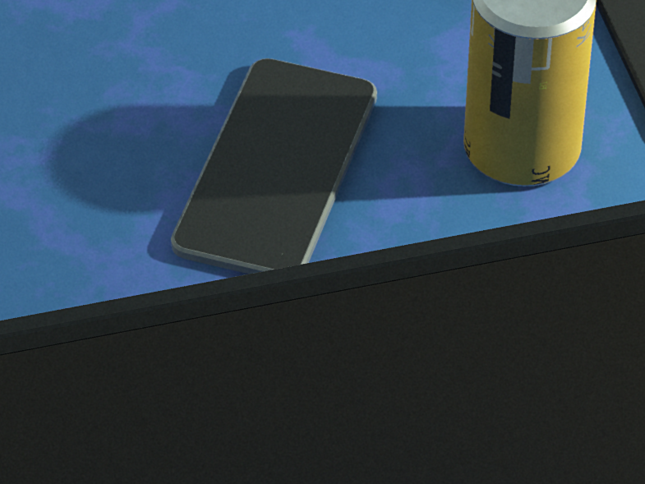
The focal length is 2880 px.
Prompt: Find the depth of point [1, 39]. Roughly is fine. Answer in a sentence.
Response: The camera depth at point [1, 39] is 168 centimeters.

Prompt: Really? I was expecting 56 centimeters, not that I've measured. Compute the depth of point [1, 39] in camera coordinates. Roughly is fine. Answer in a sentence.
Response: The depth of point [1, 39] is 168 centimeters.

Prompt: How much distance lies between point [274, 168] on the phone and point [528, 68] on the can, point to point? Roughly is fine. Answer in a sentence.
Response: A straight line from point [274, 168] on the phone to point [528, 68] on the can would be 16 centimeters long.

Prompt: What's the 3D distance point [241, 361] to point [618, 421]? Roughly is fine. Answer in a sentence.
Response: A straight line from point [241, 361] to point [618, 421] would be 17 centimeters long.

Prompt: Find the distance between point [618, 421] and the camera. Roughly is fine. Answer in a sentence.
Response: Measured from the camera, point [618, 421] is 109 centimeters away.

